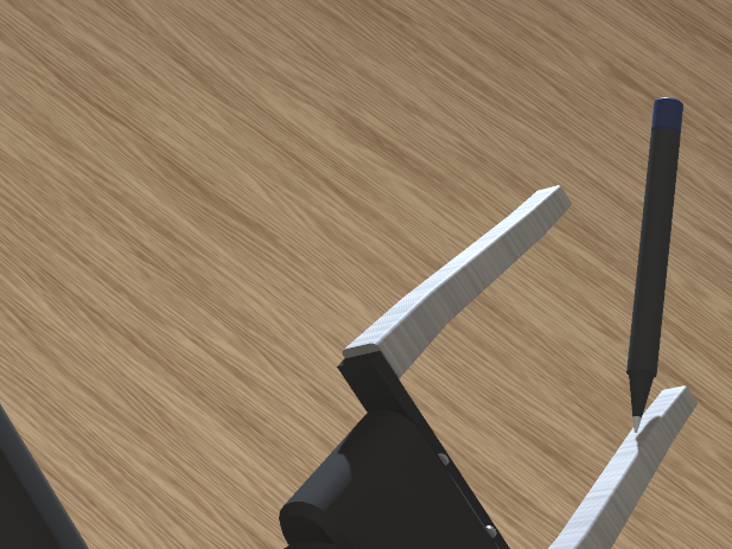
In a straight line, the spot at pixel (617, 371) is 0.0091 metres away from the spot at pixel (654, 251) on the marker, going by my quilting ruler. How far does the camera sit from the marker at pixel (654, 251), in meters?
About 1.46 metres.
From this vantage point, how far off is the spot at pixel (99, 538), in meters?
About 3.11 metres.
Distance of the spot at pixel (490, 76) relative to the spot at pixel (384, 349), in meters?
About 2.41 metres.
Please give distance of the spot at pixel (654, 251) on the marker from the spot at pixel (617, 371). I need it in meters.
That 0.0091 metres doesn't fit this picture. I'd estimate 1.93 metres.
